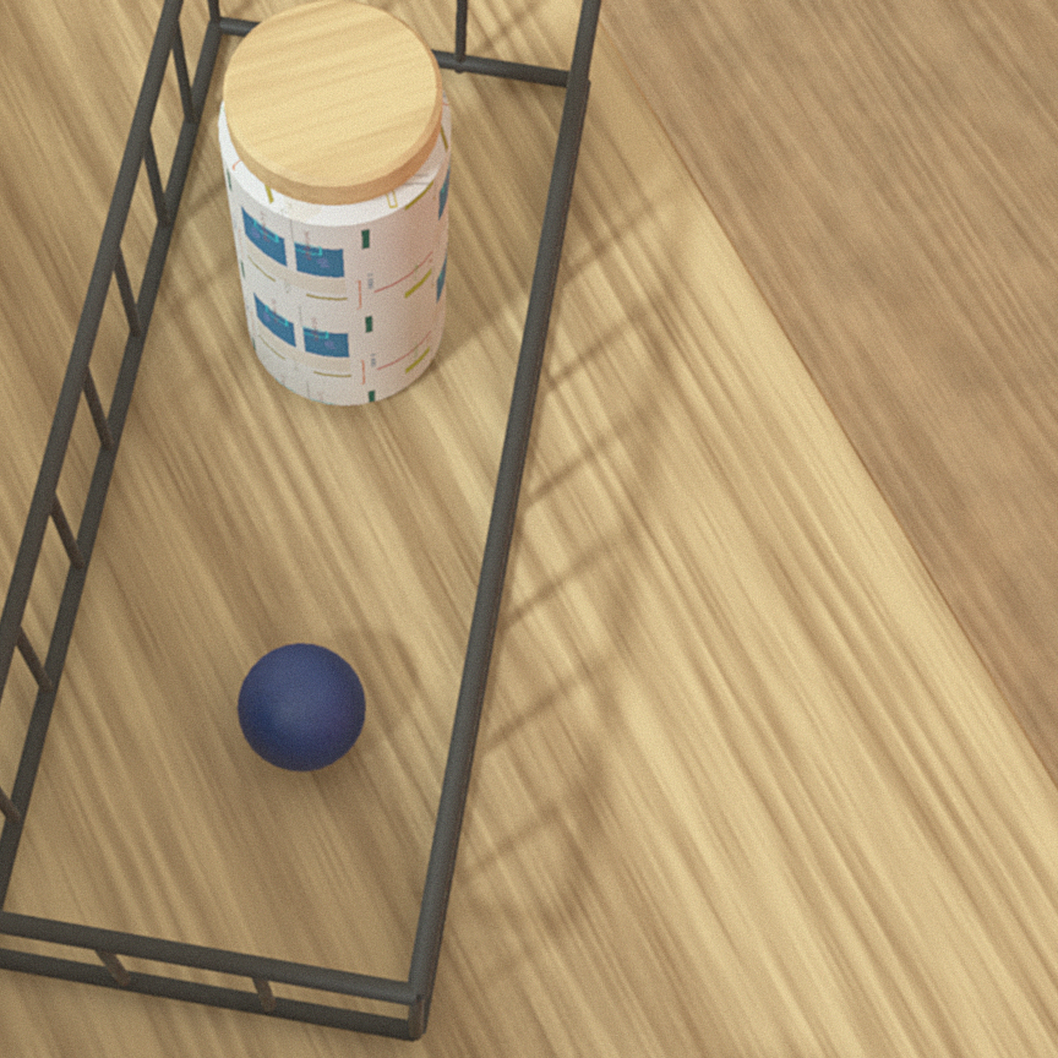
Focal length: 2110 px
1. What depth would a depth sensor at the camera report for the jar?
Roughly 62.9 cm.
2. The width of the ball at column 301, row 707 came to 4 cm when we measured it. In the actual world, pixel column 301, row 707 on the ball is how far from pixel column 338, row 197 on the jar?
It comes to 15.8 cm.
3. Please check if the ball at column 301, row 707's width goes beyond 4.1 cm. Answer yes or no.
no
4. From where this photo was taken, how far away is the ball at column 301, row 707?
It's 65.4 cm away.
